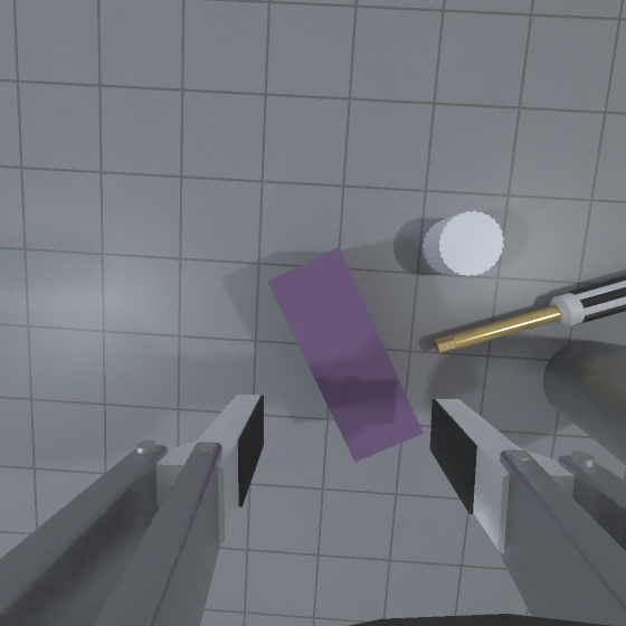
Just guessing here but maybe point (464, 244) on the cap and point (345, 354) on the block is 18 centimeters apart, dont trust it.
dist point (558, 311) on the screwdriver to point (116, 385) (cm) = 26.1
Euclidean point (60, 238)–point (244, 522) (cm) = 20.8
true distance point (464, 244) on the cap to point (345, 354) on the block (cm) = 8.1
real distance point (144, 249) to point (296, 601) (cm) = 24.7
